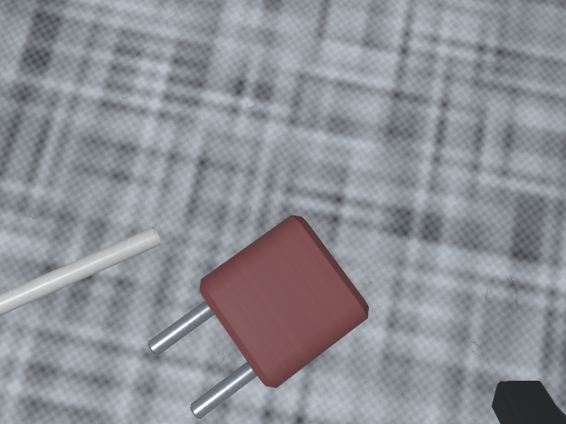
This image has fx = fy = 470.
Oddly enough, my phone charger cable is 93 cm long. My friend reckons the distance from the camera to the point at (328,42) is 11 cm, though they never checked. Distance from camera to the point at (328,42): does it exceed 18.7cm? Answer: No
